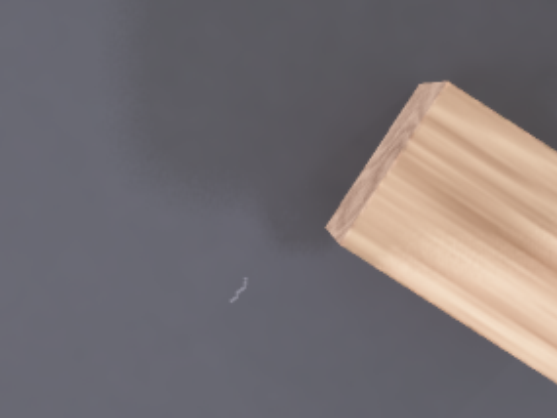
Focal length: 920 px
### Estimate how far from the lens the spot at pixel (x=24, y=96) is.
approx. 22.2 cm

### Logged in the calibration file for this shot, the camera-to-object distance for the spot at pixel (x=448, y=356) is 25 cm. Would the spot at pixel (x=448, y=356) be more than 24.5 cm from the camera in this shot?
yep

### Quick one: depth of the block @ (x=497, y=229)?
approx. 21.6 cm

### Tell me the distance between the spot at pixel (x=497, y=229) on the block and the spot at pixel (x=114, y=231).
approx. 9.6 cm

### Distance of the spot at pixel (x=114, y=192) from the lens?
approx. 23.9 cm

